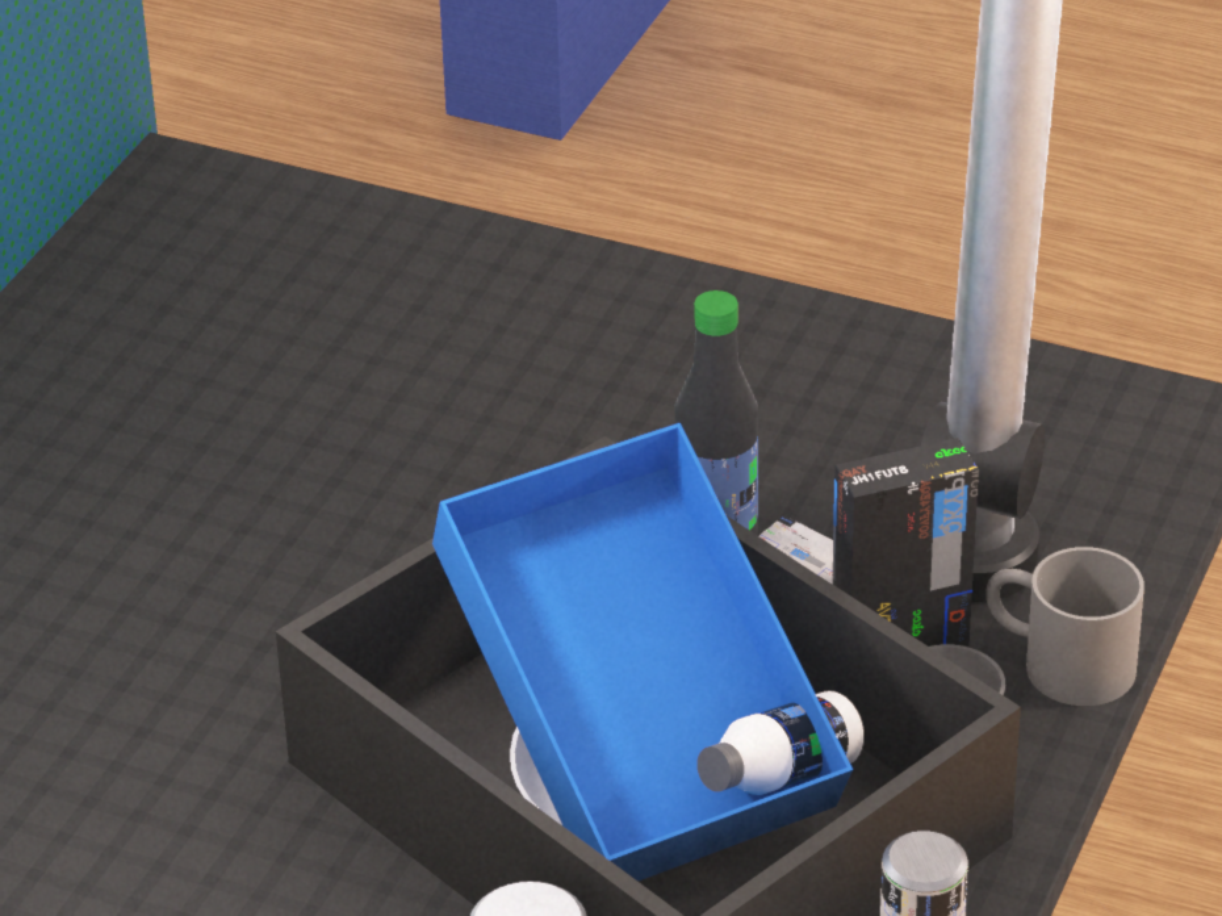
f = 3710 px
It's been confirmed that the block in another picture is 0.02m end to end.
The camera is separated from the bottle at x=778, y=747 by 2.4m.
